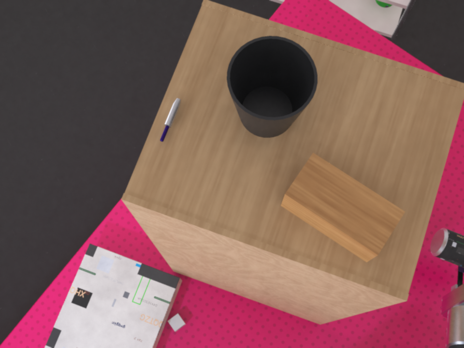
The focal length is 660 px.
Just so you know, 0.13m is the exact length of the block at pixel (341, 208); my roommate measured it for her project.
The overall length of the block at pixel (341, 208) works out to 0.13m.
